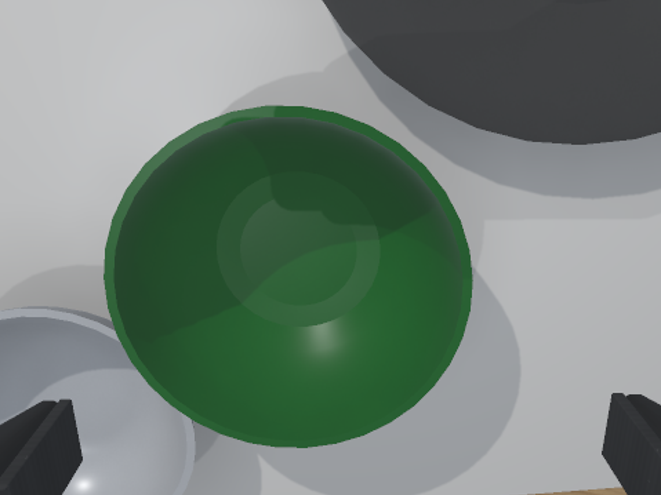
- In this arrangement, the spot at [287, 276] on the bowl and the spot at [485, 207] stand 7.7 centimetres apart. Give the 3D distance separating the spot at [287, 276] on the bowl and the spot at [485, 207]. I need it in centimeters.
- 7.7 centimetres.
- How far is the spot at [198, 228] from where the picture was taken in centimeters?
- 22.1 centimetres.
